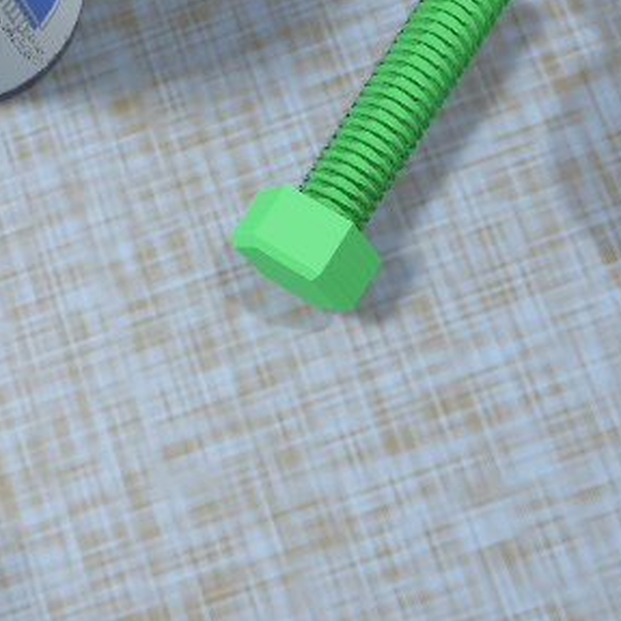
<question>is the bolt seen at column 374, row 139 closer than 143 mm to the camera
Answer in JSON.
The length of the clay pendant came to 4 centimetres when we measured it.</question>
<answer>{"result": false}</answer>
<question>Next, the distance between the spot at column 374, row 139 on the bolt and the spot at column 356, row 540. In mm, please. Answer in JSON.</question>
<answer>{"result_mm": 100}</answer>
